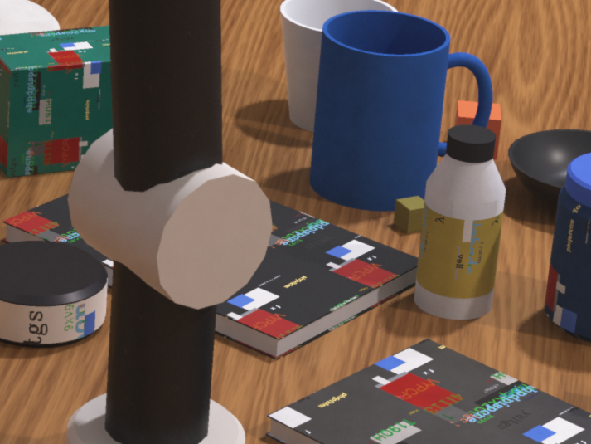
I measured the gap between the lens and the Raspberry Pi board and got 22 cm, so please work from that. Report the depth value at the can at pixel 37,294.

Somewhere near 154 cm.

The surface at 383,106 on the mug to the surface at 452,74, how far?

I'd say 29 cm.

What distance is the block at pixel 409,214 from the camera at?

About 173 cm from the camera.

